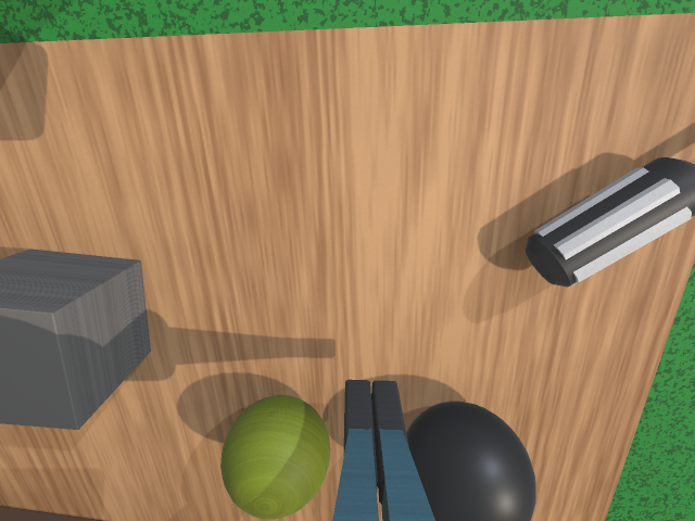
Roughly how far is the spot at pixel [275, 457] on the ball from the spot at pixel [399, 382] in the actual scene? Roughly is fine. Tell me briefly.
It's about 0.06 m.
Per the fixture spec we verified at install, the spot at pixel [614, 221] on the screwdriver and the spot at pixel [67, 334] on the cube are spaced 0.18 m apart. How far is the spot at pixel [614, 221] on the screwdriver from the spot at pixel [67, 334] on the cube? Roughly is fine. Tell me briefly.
0.18 m
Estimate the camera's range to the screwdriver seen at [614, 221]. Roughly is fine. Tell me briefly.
0.11 m from the camera.
